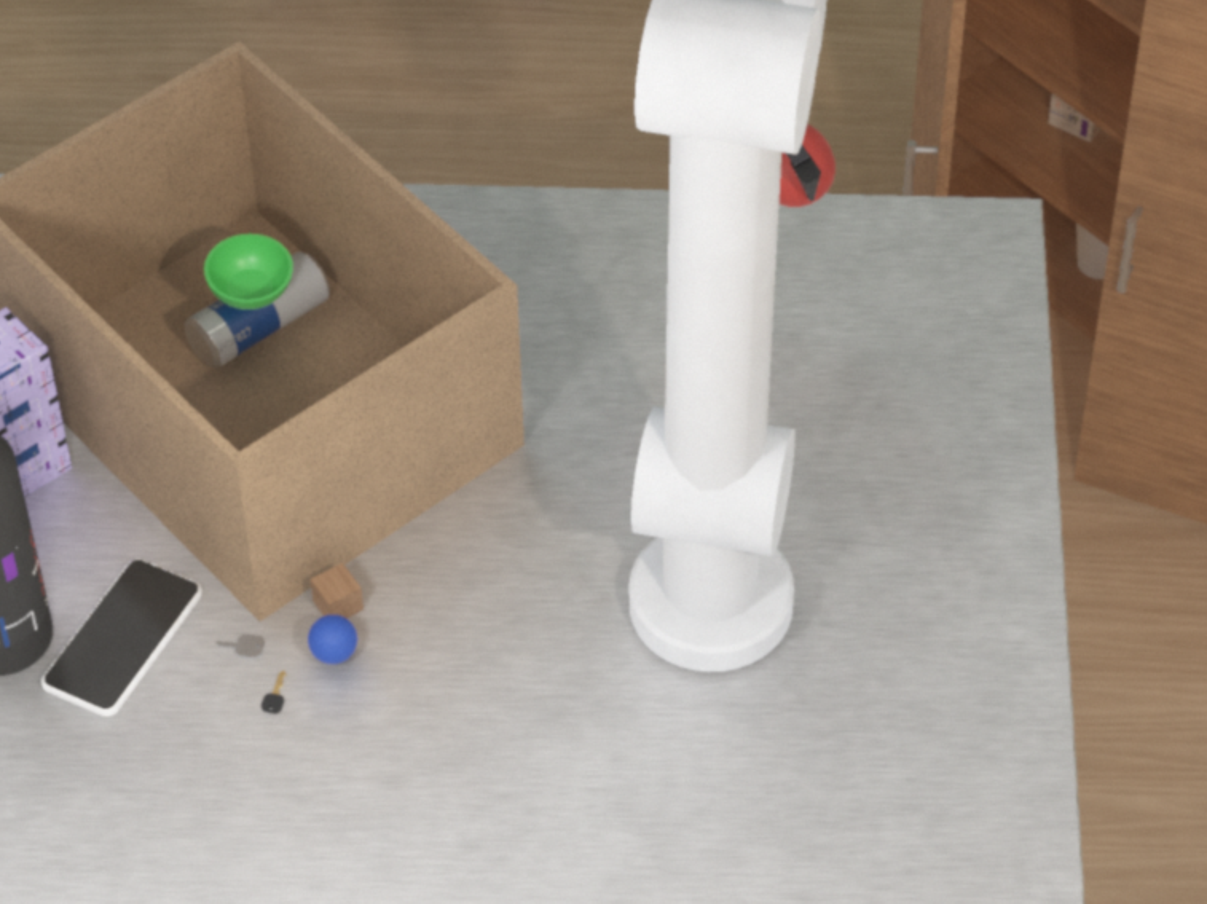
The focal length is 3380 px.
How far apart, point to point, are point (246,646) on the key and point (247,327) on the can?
That's roughly 0.33 metres.
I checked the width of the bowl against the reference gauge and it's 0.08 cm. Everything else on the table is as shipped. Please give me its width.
It looks closer to 0.08 metres, so I'd double-check that 0.08 cm.
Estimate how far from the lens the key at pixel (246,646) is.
Approximately 2.93 metres.
